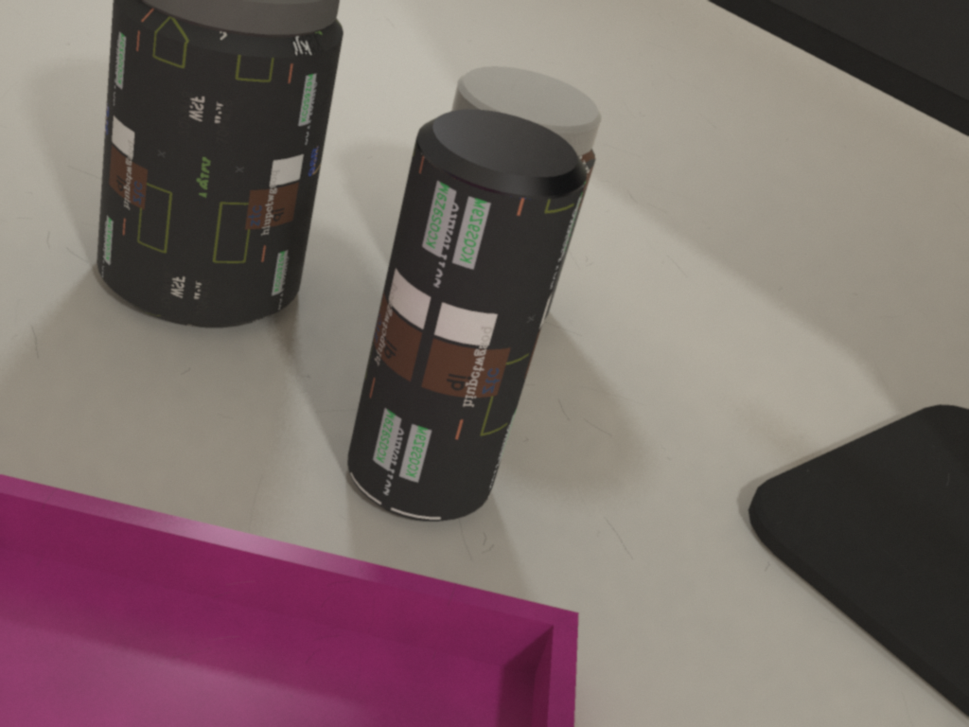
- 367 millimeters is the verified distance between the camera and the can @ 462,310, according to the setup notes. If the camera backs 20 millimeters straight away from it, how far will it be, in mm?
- 387 millimeters.
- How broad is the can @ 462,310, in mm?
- About 51 millimeters.
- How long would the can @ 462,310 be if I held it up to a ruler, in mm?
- About 139 millimeters.
